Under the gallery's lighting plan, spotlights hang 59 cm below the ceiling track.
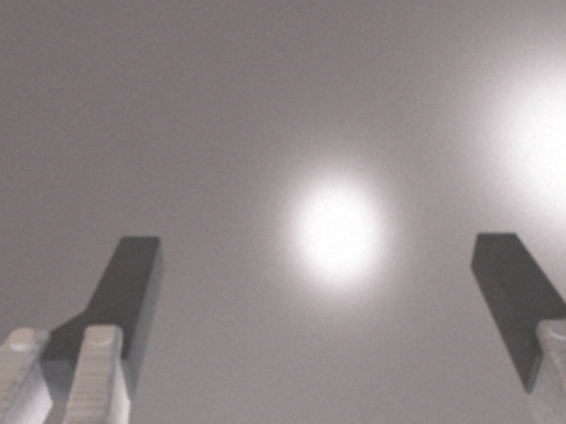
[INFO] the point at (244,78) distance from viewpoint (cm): 32.2
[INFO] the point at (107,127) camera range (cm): 34
